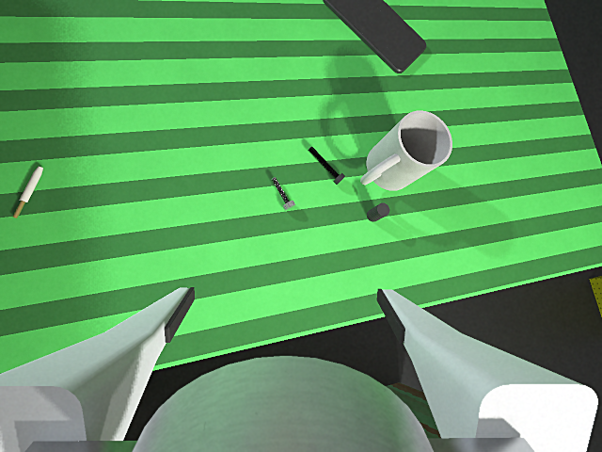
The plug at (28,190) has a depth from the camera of 0.366 m.
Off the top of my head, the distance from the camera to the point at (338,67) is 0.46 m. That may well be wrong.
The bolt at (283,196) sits 0.426 m from the camera.
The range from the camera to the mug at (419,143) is 0.455 m.
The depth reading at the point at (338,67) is 0.492 m.
